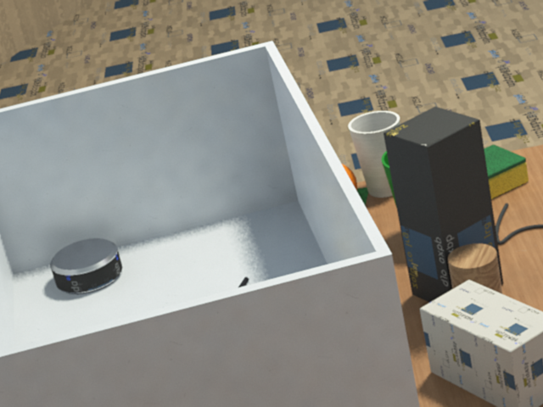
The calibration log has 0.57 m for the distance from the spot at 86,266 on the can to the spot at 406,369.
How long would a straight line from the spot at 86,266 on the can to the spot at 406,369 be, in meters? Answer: According to the information above, 0.57 m.
